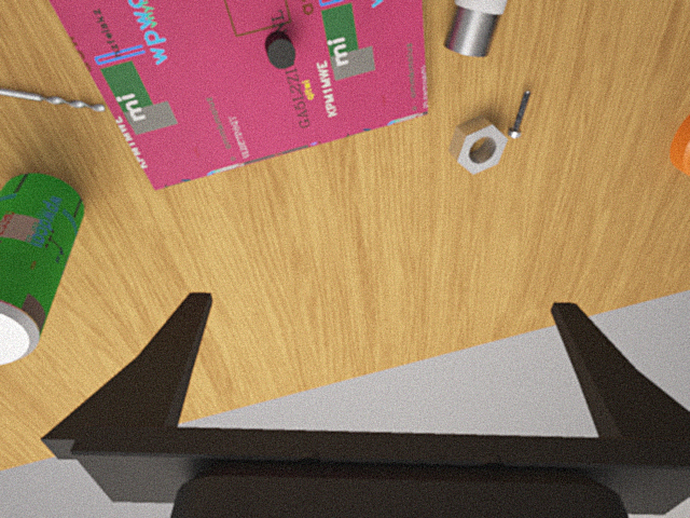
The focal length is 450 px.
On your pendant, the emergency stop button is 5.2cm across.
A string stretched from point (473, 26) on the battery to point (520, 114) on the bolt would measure 10.5cm.
